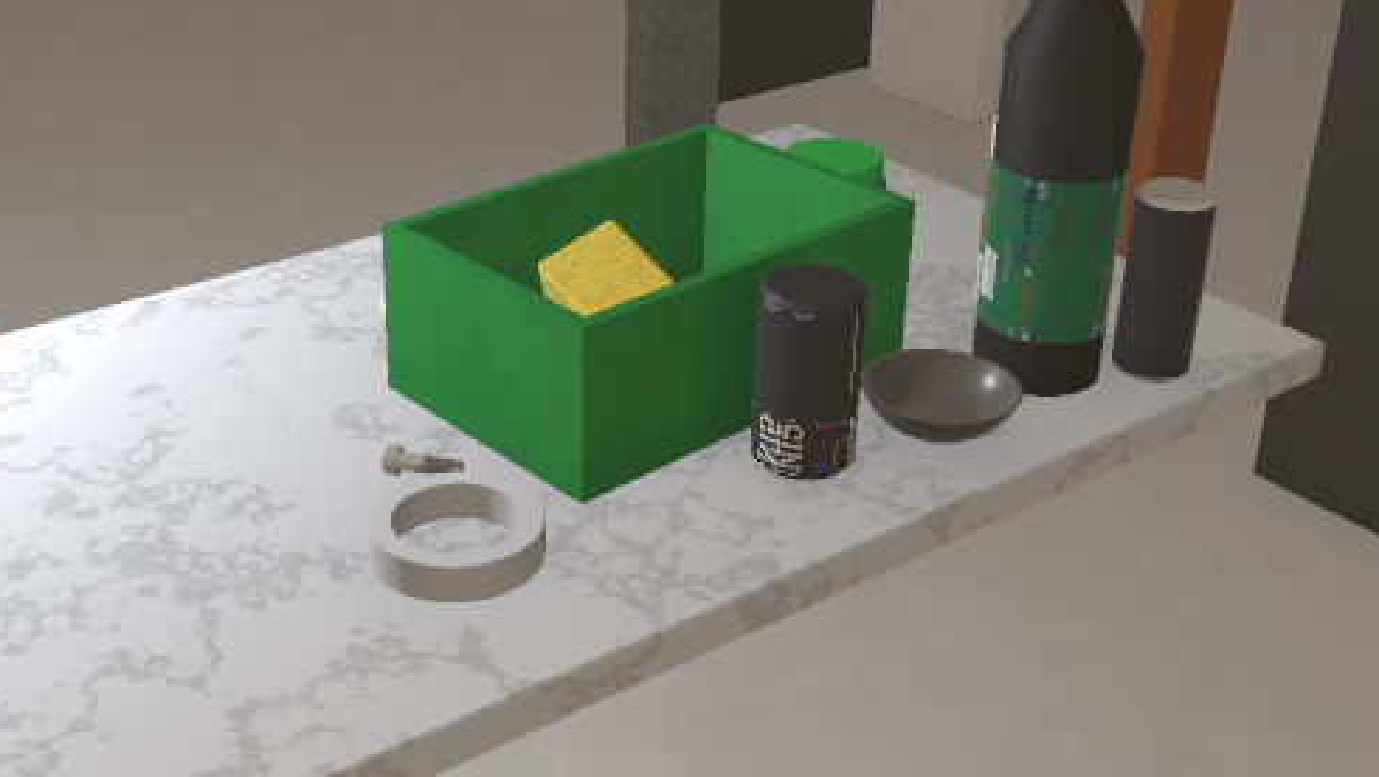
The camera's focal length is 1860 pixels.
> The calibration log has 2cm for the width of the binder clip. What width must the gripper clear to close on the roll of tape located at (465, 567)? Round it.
About 10cm
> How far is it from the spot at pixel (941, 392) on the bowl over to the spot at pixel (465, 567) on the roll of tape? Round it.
About 39cm
